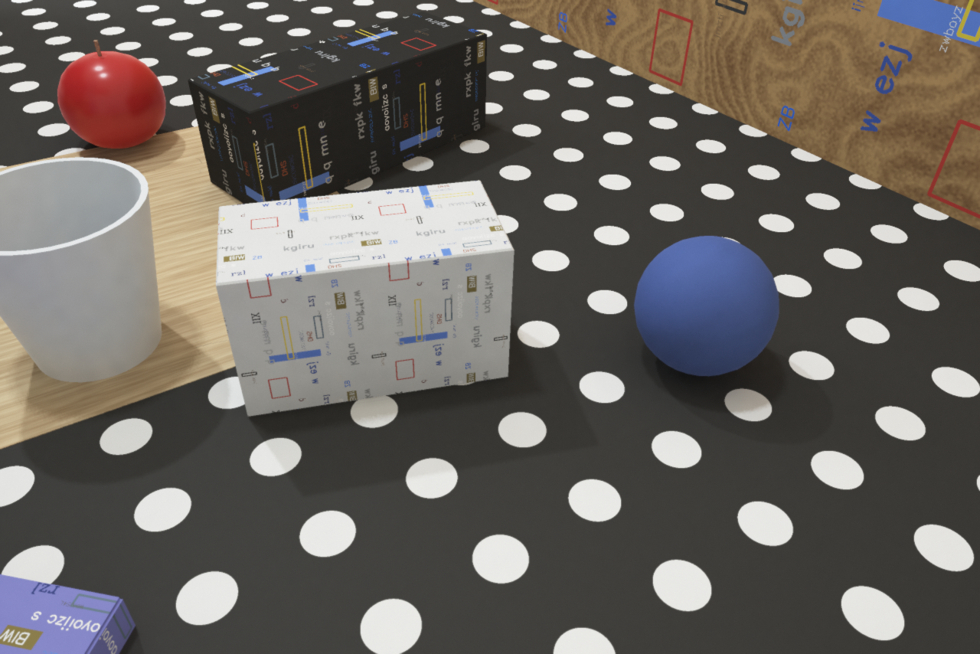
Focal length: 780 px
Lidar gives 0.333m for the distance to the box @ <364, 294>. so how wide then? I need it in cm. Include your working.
Distance ≈ 33.3 cm (your figure)
Endpoints: (223, 312), (512, 283)
Apparent size = √((512 - 223)² + (312 - 283)²) = 290 px
True size = distance × apparent size / focal length = 33.3 × 290 / 780 = 12.4 cm
